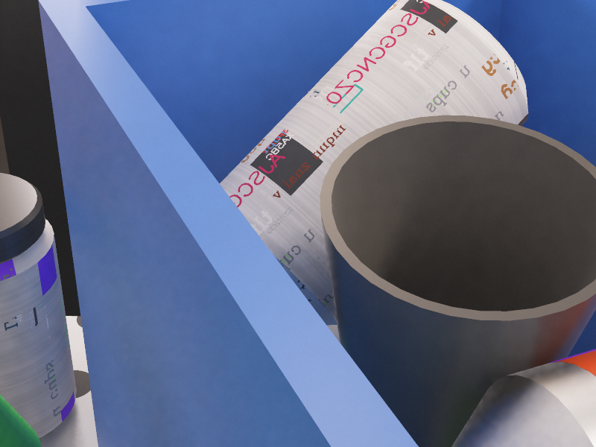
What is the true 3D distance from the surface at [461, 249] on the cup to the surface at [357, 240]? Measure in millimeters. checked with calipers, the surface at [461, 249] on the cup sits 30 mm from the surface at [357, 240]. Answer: 30 mm
